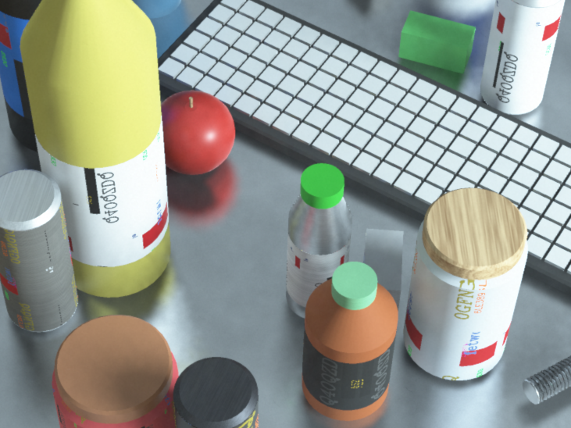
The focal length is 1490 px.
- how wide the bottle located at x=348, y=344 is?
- about 2.4 inches
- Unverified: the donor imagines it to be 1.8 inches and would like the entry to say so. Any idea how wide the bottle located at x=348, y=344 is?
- about 2.4 inches
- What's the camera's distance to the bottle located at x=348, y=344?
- about 39.1 inches
